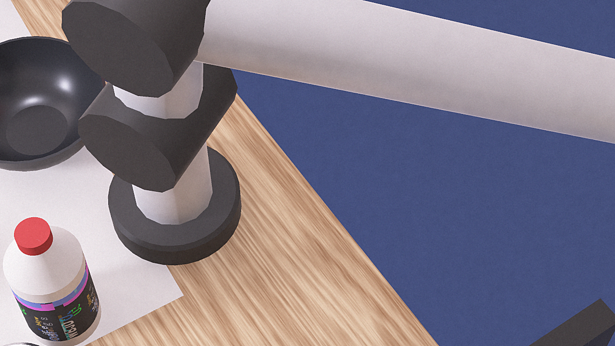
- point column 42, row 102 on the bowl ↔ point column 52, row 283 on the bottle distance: 302 millimetres.
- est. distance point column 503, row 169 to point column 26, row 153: 1271 millimetres.
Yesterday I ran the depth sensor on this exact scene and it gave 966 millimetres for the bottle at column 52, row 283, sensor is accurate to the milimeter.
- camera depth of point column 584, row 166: 2254 millimetres.
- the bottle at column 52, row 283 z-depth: 966 millimetres.
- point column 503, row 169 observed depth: 2249 millimetres.
